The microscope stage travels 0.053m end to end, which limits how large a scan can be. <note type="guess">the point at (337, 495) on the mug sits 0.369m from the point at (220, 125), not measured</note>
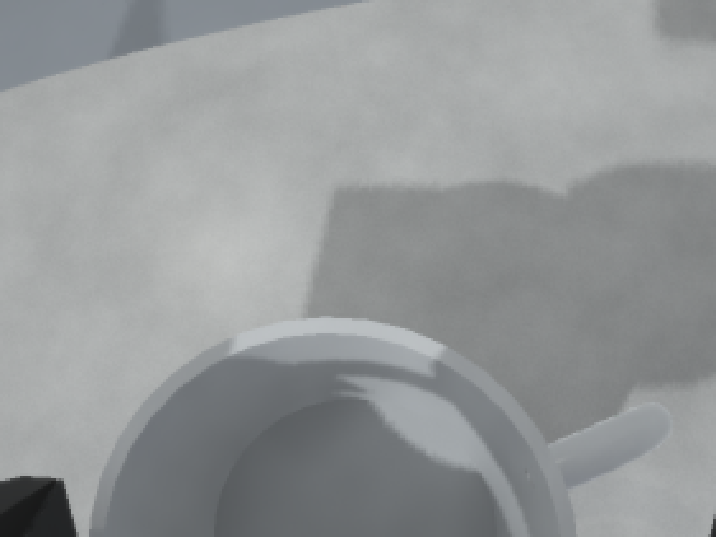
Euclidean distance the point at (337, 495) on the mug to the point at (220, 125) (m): 0.128
